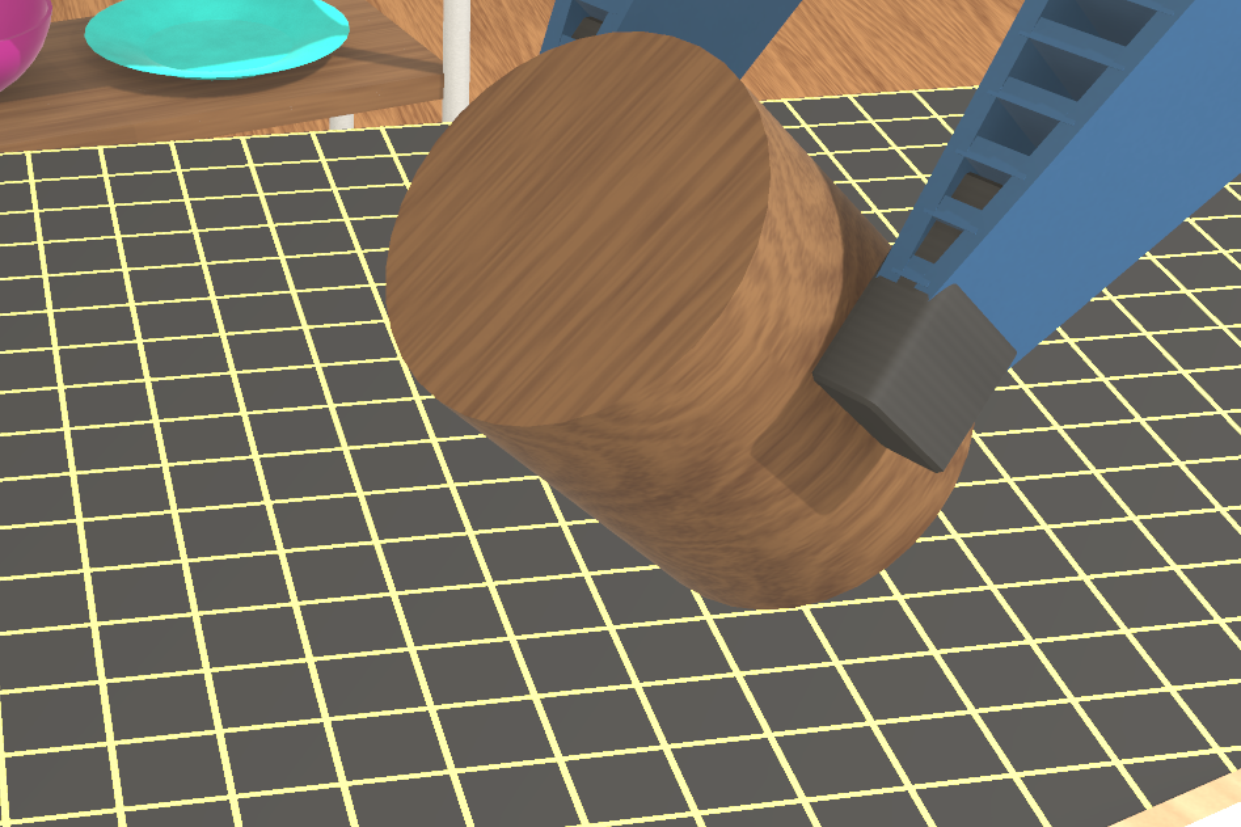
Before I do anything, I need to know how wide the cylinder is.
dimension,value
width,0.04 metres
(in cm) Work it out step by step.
True size ≈ 4.0 cm (your figure)
Answer: 4.0 cm
